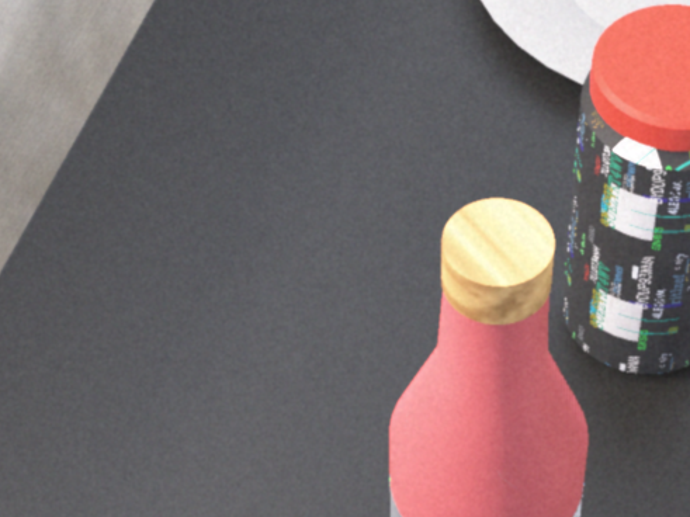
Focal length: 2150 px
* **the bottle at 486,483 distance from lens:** 62.2 centimetres.
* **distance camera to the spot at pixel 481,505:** 62.6 centimetres.
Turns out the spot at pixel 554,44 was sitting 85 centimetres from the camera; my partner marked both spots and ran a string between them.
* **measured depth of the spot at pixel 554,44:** 85 centimetres.
